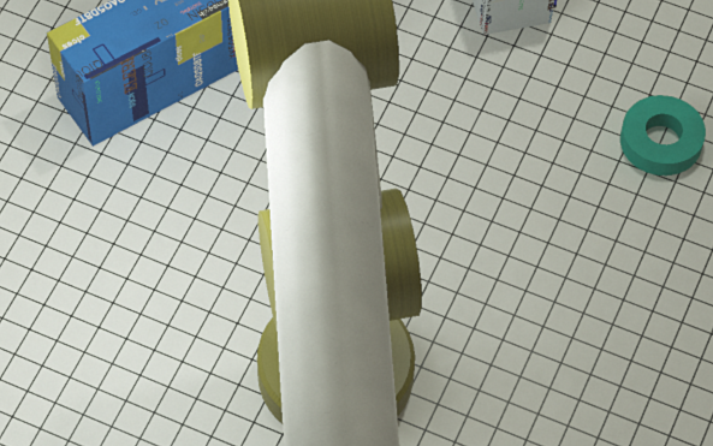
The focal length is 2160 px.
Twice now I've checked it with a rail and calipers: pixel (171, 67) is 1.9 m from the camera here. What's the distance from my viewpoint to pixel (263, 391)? 1.77 m
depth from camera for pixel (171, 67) 1.9 m
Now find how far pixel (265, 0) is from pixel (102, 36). 0.37 m
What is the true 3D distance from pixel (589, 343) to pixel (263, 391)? 0.28 m
